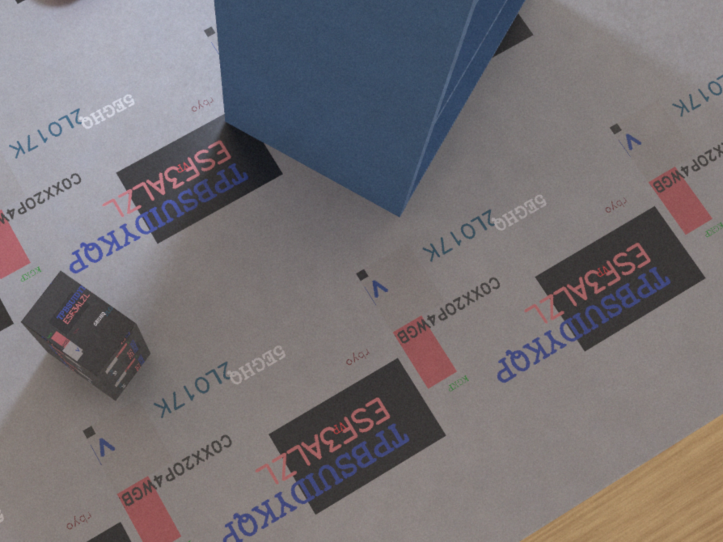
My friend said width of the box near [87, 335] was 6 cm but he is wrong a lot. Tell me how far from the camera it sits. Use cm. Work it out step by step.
Physical span ≈ 7.5 cm
Opposite edges: (65, 365), (109, 304)
Span in pixels = √((109 - 65)² + (365 - 304)²) = 75 px
Focal length ≈ 1250 px
Distance = focal length · physical span / span in pixels = 1250 · 7.5 / 75 = 125.0 cm
